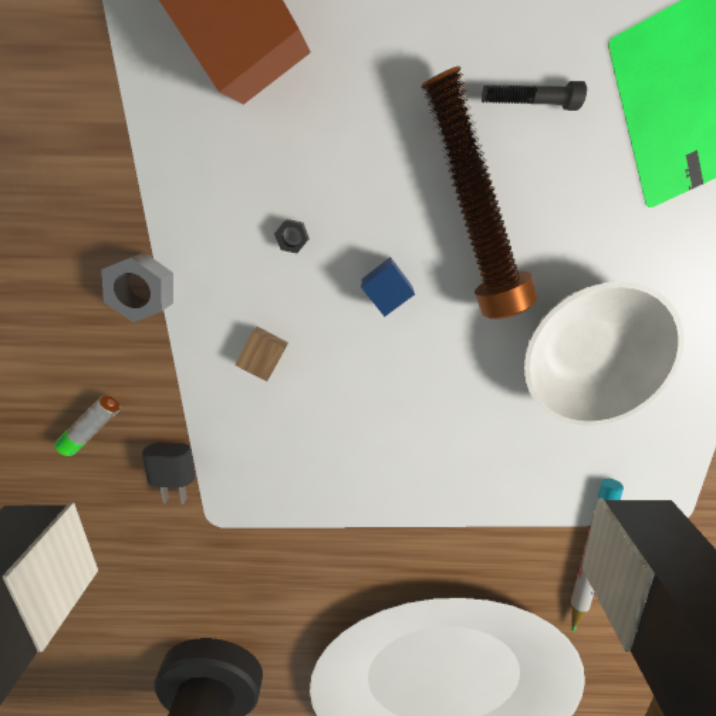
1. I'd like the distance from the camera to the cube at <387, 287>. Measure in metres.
0.244 meters
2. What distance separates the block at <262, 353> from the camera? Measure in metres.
0.272 meters
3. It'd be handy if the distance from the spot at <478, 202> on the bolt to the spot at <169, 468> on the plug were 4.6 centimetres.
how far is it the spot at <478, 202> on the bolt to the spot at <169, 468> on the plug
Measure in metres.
0.248 meters
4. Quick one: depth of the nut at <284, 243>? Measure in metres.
0.251 meters
